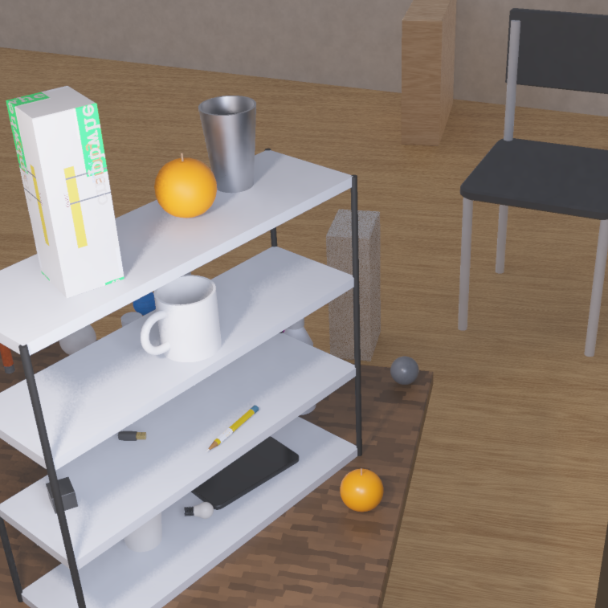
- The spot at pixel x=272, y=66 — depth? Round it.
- 204 inches, roughly.
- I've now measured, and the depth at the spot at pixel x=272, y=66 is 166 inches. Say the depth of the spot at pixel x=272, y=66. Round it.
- 166 inches, as you mentioned.
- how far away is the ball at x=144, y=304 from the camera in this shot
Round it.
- 51 inches.
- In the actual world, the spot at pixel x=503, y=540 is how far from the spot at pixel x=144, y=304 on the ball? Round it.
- 37 inches
